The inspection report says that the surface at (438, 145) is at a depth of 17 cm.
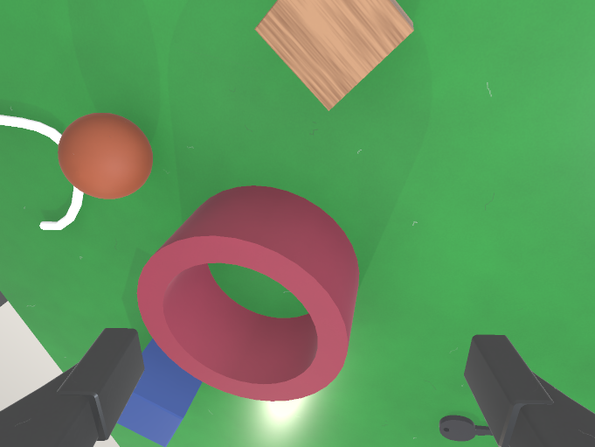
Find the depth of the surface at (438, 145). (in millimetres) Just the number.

170

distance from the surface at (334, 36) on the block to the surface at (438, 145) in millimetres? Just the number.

72

